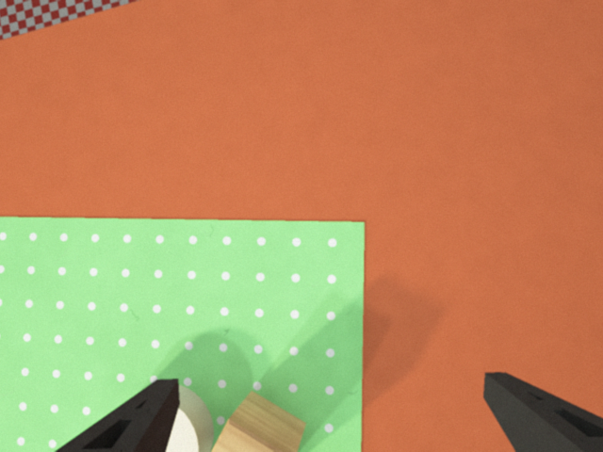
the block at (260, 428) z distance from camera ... 20.7 cm
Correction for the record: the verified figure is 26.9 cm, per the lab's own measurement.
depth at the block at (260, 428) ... 26.9 cm
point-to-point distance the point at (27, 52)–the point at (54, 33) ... 2.5 cm
